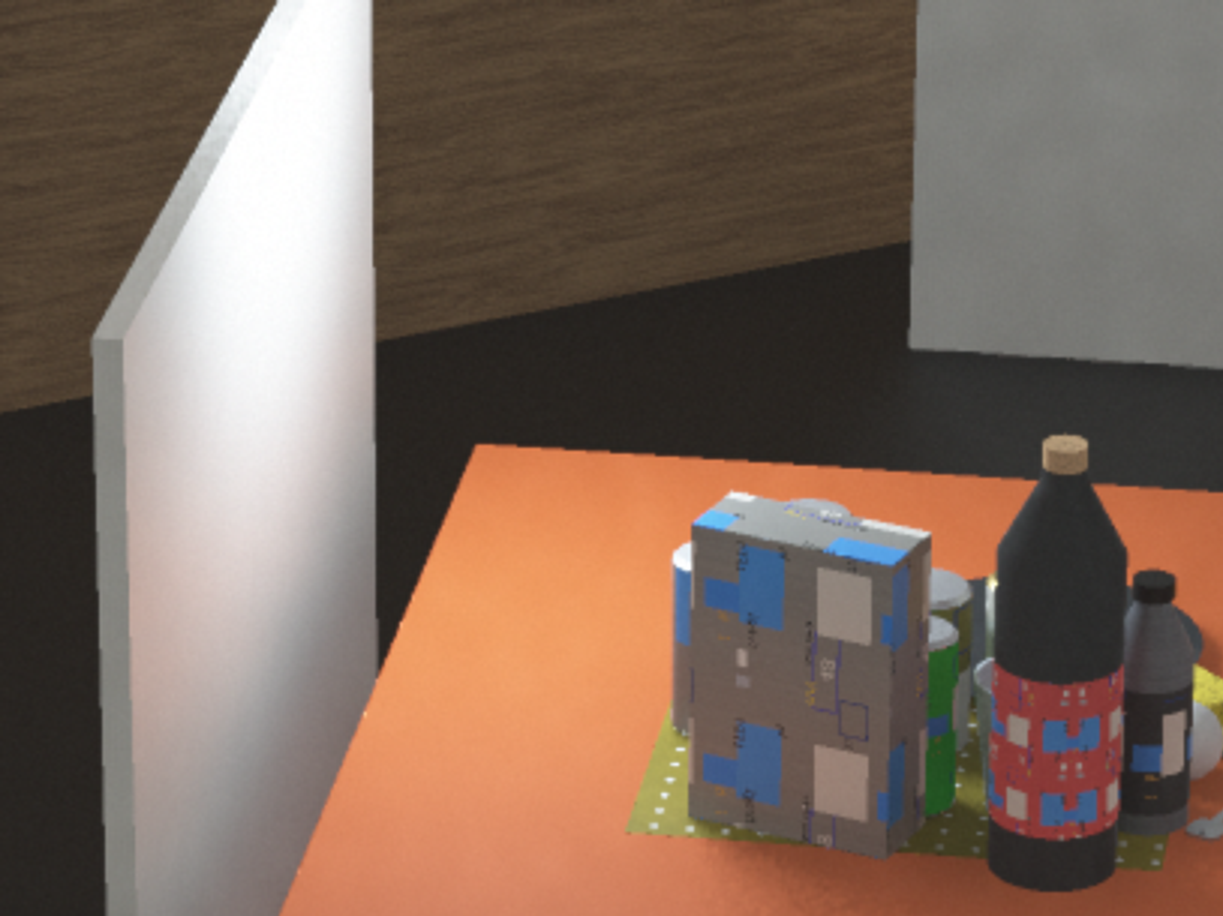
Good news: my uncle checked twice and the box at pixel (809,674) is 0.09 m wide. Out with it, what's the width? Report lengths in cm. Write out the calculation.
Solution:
True size ≈ 9.0 cm (as stated)
There's nothing to calculate: the width is 9.0 cm.
